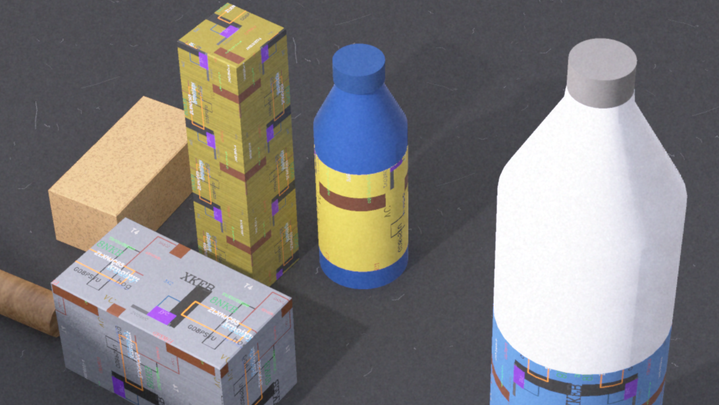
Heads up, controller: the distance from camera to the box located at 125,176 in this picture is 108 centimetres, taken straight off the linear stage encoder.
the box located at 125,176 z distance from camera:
108 centimetres
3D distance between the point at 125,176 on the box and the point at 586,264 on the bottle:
36.7 centimetres
